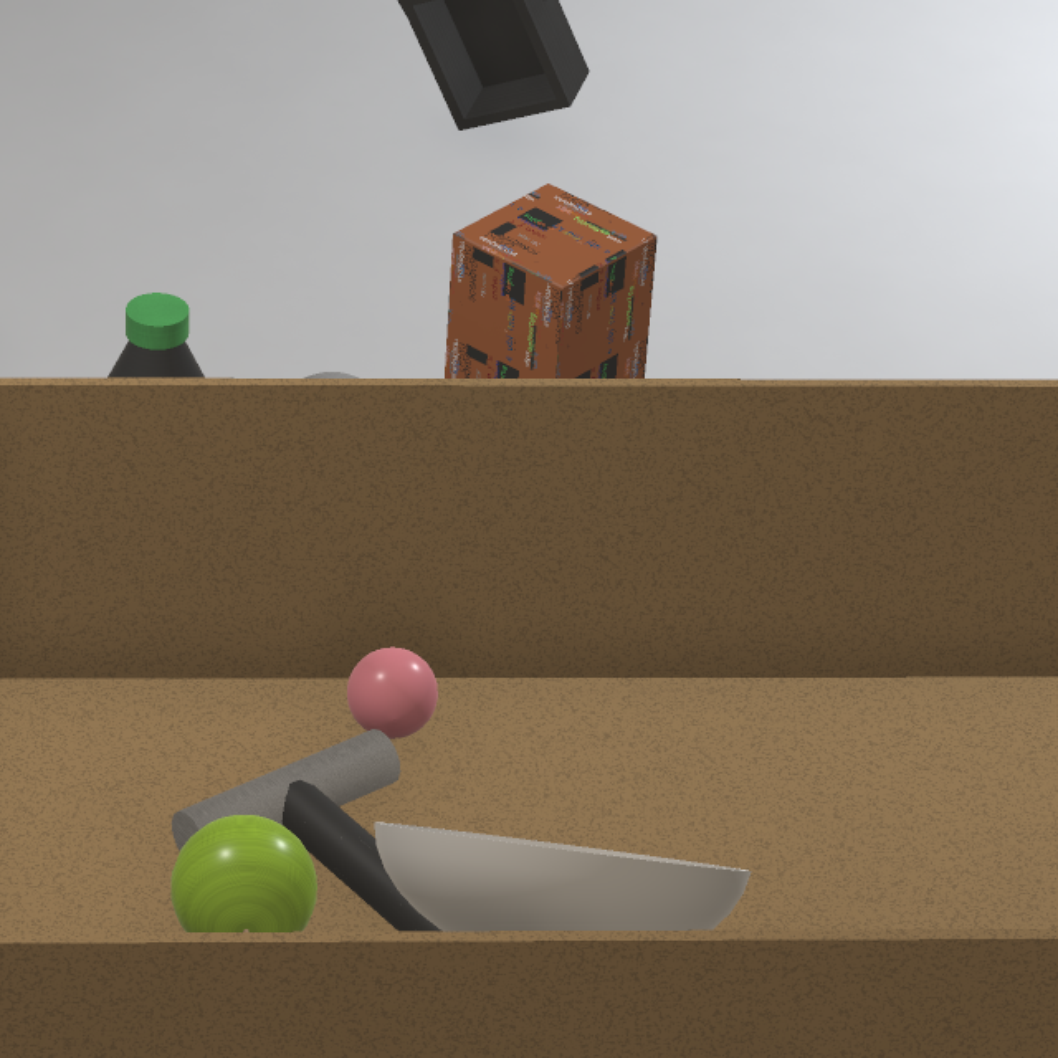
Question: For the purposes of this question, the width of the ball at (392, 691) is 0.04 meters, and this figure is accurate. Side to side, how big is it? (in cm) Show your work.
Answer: Real size ≈ 4.0 cm (given)
There's nothing to calculate: the width is 4.0 cm.
